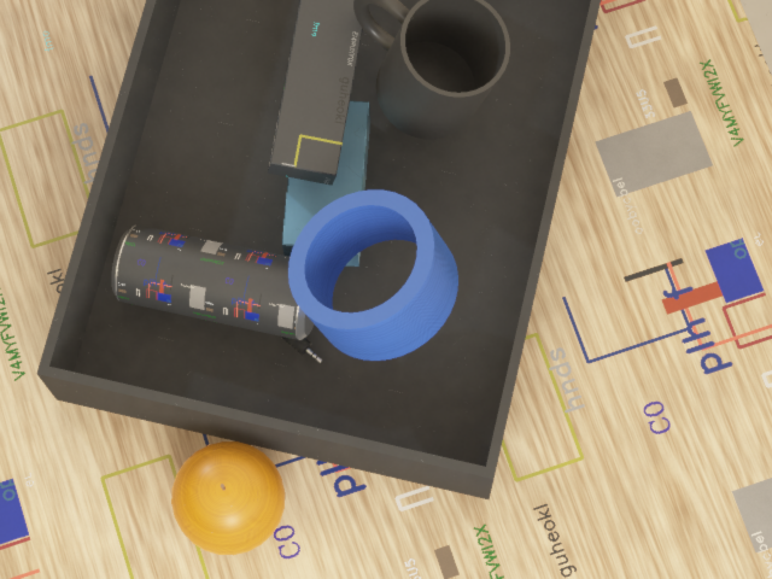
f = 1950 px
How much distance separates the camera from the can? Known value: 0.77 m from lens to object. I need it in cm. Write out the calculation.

Distance = 77.0 cm (as stated)
No estimate is needed, so the answer is 77.0 cm.
